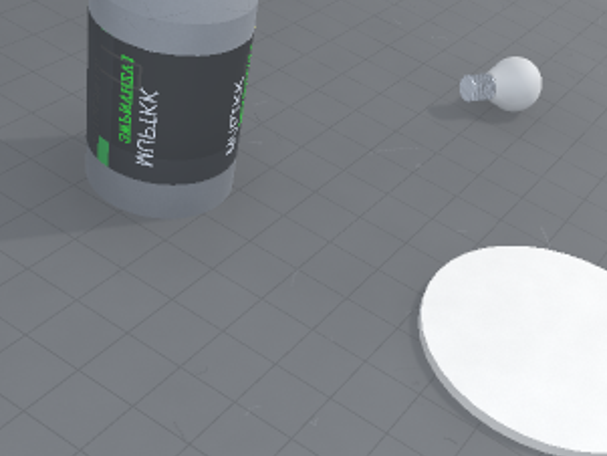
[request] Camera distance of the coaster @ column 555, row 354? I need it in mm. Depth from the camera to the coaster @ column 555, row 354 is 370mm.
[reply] 370mm
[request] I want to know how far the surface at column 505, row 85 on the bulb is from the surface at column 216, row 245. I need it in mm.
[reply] 191mm
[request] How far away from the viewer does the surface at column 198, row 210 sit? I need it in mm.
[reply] 406mm
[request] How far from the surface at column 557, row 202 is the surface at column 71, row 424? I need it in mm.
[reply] 255mm
